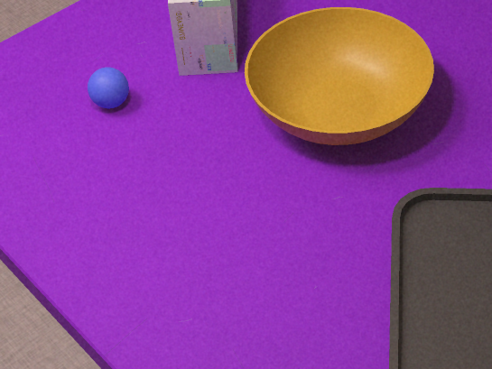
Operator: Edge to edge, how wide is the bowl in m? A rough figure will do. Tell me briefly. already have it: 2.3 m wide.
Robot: That 2.3 m doesn't fit this picture. I'd estimate 0.17 m.
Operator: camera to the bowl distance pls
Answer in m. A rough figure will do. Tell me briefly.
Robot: That's 1.11 m.
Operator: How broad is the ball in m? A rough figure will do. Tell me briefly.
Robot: My estimate is 0.04 m.
